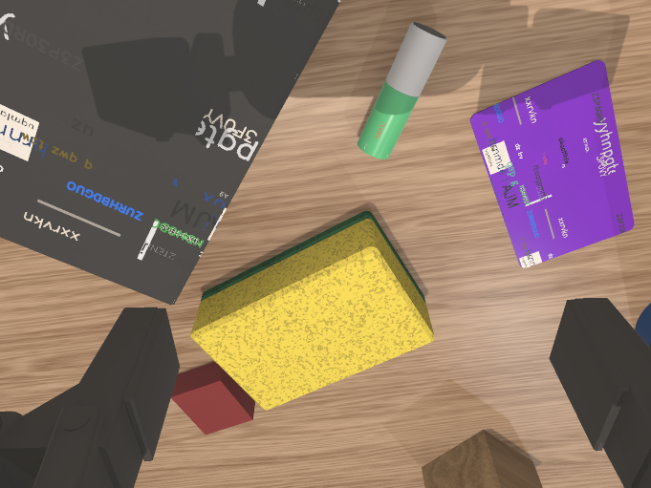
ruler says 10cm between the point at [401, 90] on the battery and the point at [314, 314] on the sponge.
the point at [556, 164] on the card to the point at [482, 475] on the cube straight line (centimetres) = 18.7
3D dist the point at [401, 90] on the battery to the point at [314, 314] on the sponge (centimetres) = 10
